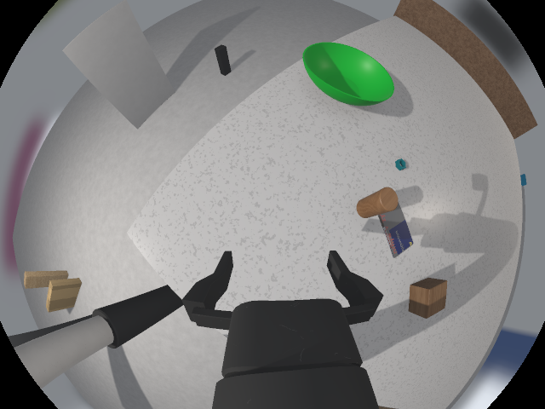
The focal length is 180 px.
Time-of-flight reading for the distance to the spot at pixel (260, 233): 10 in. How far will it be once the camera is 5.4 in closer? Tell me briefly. That comes to 4.6 in.
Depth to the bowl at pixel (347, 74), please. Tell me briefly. The depth of the bowl at pixel (347, 74) is 12.4 in.
